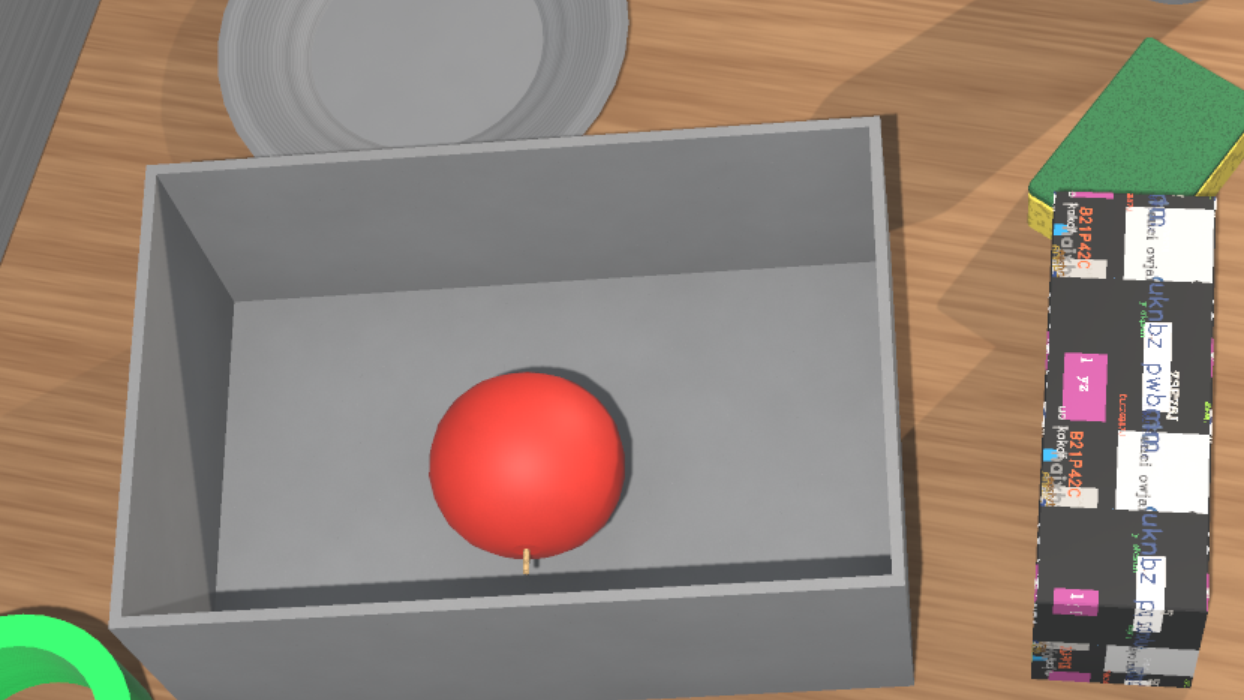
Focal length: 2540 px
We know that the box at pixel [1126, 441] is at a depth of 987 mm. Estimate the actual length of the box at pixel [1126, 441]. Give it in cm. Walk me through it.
Depth ≈ 98.7 cm (from the question)
Edges: (1117, 683), (1140, 193)
Apparent size = √((1140 − 1117)² + (683 − 193)²) = 491 px
Real size = depth × apparent size / focal length = 98.7 × 491 / 2540 = 19.1 cm
